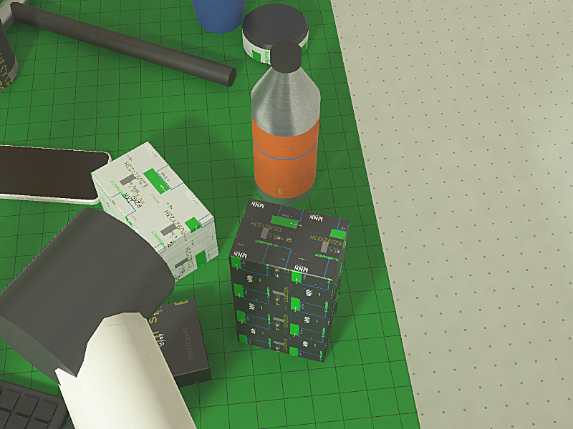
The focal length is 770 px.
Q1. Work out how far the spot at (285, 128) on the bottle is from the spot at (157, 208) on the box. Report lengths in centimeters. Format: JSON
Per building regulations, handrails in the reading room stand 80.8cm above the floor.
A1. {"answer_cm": 15.1}

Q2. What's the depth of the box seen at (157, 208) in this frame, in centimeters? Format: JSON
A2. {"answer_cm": 77}

